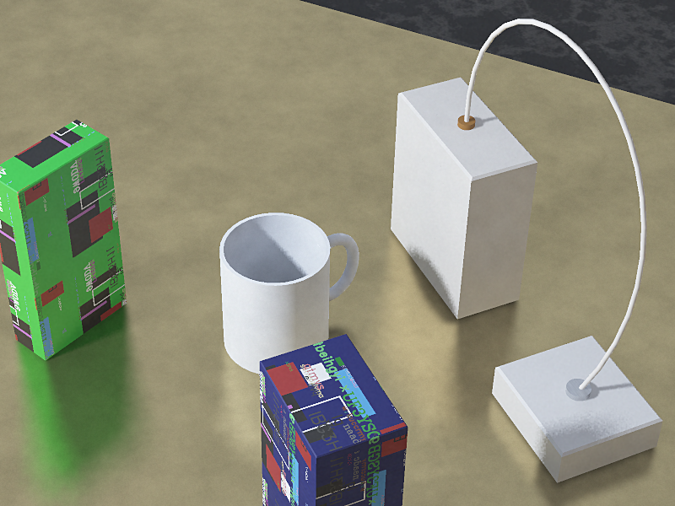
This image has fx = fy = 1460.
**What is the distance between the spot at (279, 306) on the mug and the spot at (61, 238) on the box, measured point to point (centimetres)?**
approximately 17.9 cm

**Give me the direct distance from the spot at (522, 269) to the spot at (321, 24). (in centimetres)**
approximately 46.8 cm

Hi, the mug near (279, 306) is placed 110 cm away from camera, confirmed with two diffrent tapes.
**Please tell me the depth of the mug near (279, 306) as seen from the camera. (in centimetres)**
110 cm

